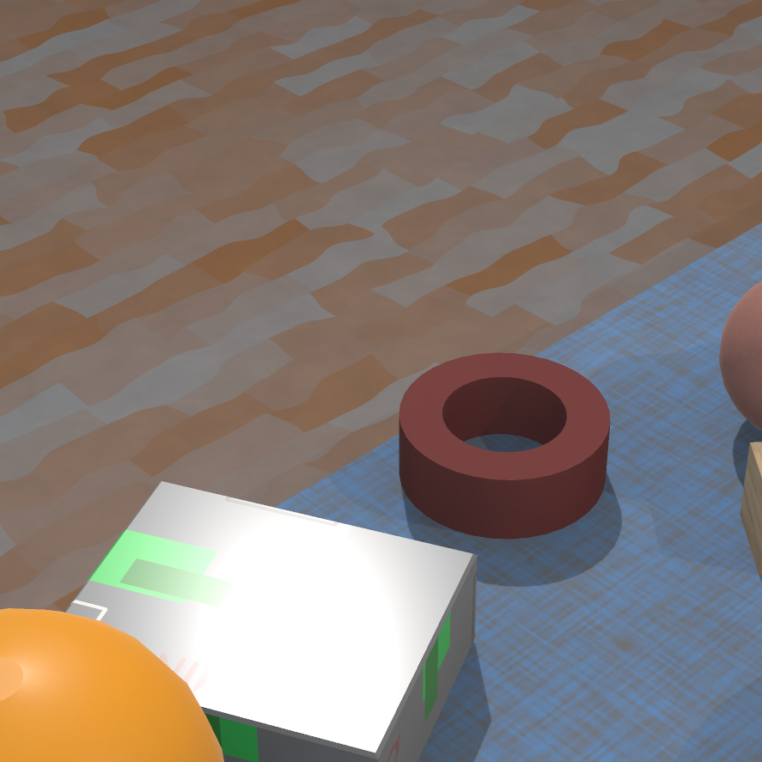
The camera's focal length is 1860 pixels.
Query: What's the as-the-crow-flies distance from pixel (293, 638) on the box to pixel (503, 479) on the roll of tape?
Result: 8.1 centimeters
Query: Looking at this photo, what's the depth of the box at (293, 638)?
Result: 39.8 centimeters
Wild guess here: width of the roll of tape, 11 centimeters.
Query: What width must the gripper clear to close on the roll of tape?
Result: 5.3 centimeters
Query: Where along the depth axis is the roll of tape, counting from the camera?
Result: 45.6 centimeters
